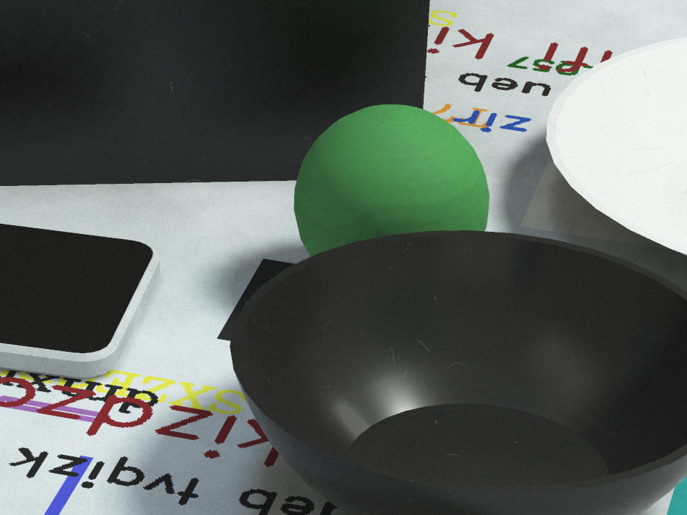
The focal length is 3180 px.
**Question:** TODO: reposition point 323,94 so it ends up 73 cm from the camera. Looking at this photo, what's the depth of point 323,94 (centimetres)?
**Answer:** 98.2 cm

